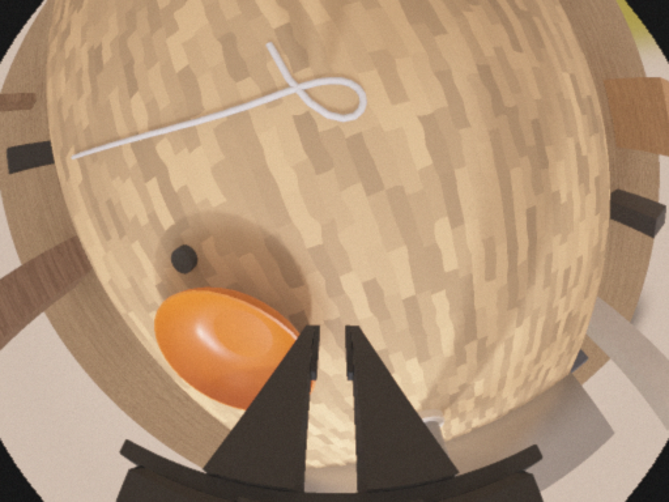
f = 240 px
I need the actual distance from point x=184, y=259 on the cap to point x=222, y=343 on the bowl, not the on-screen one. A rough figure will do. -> About 0.13 meters
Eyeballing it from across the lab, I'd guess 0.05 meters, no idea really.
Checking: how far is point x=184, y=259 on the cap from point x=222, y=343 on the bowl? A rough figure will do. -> About 0.13 meters
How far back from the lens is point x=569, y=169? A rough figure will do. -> About 0.19 meters
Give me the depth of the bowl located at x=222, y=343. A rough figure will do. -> About 0.28 meters
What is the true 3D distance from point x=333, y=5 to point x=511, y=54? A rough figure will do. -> About 0.2 meters
